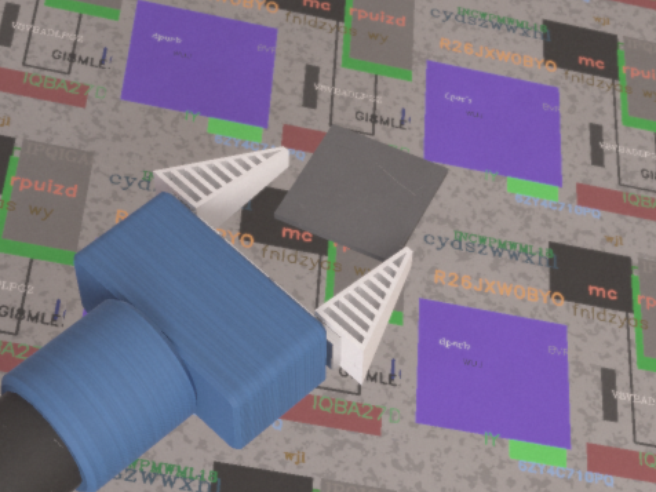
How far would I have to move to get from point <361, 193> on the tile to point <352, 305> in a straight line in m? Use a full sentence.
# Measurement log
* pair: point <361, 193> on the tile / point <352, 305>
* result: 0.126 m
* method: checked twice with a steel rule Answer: The 3D distance between point <361, 193> on the tile and point <352, 305> comes to 0.126 m.
